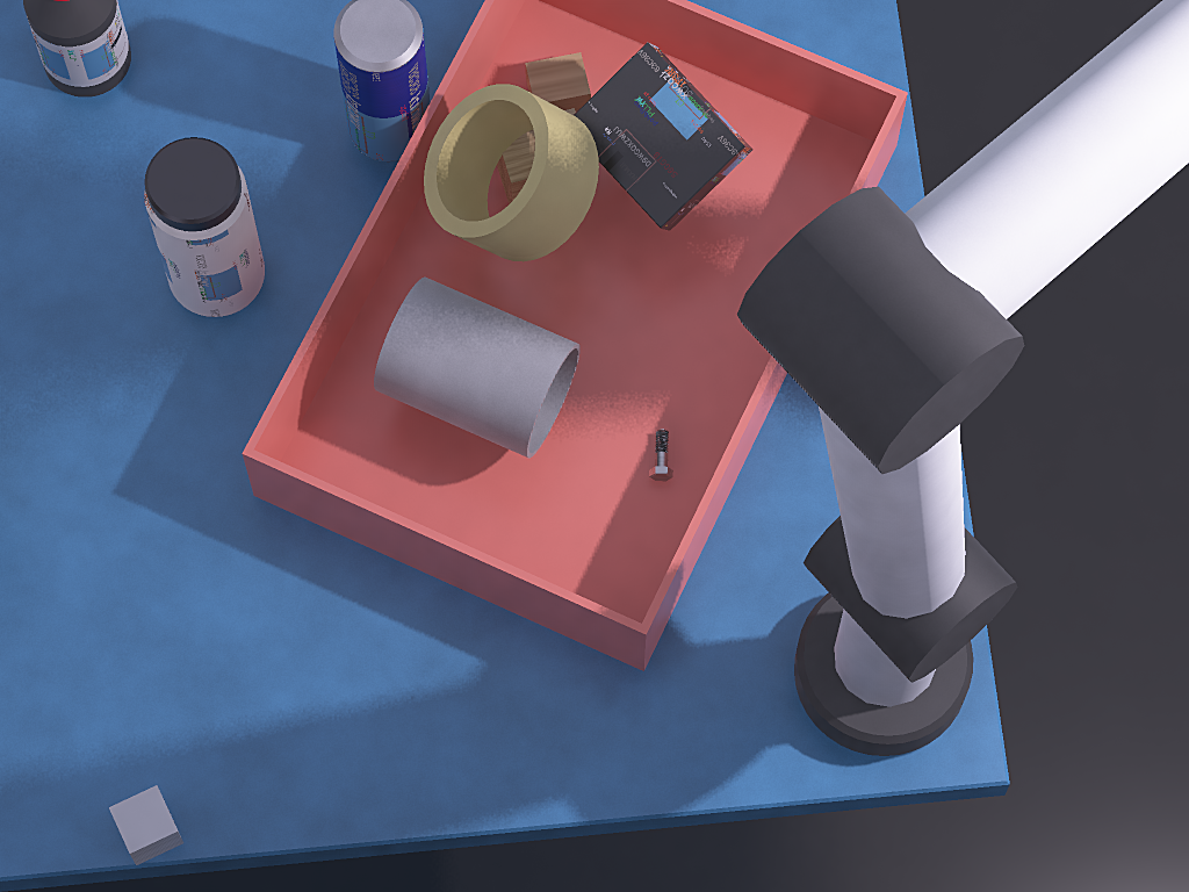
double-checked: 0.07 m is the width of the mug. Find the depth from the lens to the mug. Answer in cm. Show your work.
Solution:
Physical span ≈ 7.0 cm (as stated)
Opposite edges: (450, 423), (501, 310)
Span in the image = √((501 − 450)² + (423 − 310)²) = 124 px
Focal length ≈ 3350 px
Distance from the camera = focal length × physical span / span in the image = 3350 × 7.0 / 124 = 189.1 cm
